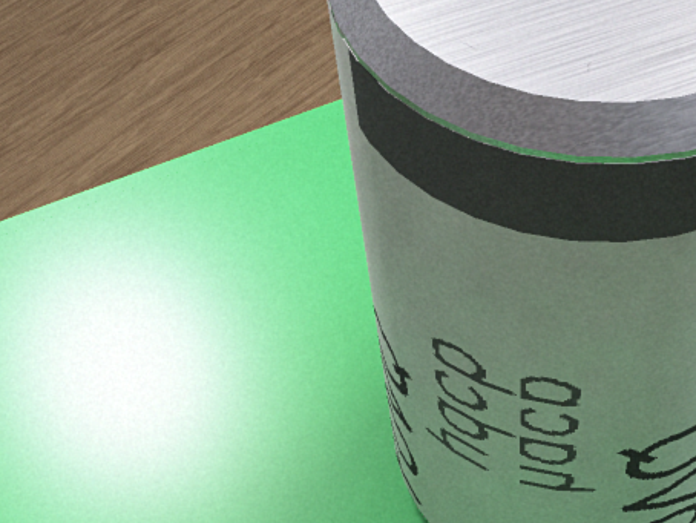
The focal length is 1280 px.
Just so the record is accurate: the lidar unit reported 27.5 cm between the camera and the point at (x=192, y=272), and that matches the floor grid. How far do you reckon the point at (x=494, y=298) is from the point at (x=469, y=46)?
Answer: 3.5 cm
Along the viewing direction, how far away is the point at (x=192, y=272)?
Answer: 27.5 cm
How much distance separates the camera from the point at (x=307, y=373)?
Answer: 25.7 cm
